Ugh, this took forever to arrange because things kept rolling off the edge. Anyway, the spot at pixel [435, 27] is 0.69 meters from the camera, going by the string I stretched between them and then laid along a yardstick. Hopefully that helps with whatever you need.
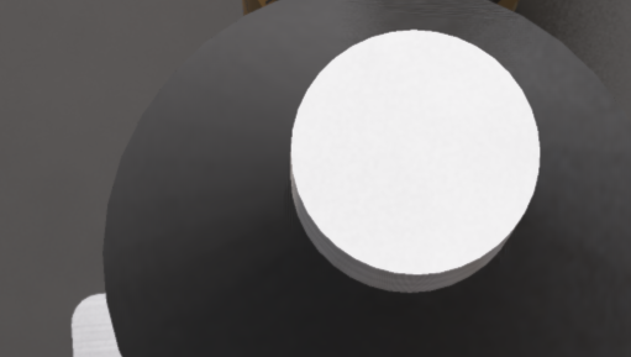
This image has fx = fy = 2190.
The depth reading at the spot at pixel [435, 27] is 0.69 meters.
